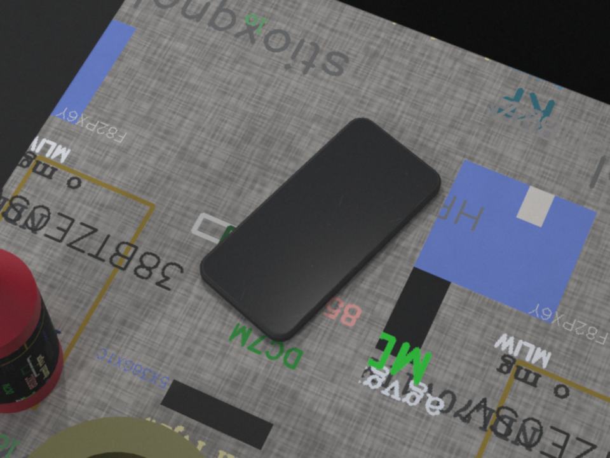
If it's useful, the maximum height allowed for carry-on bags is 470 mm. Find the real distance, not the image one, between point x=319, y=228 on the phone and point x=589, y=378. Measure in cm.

17cm

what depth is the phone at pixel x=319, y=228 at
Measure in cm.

76.4cm

